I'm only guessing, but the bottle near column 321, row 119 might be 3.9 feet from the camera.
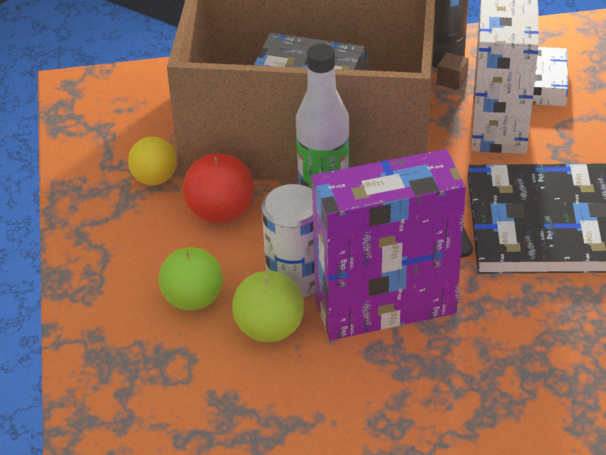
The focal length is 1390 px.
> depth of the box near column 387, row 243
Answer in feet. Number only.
4.7
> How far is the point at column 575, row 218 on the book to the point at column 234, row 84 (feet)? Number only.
1.4
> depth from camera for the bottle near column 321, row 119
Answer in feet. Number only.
5.1
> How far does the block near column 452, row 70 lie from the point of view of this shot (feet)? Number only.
5.9
